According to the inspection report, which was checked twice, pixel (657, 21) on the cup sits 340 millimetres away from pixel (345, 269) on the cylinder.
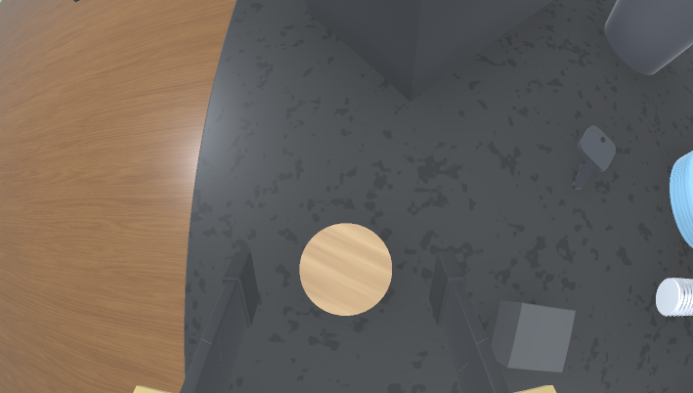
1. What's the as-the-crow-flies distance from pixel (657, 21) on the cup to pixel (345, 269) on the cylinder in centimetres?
34 cm
